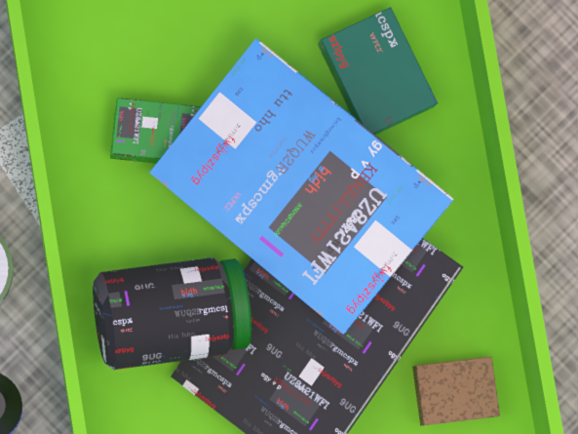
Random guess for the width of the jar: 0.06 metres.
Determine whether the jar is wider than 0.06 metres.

Yes

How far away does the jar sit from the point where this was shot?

2.33 metres

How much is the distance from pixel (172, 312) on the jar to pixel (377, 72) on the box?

0.29 metres

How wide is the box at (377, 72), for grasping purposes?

0.07 metres

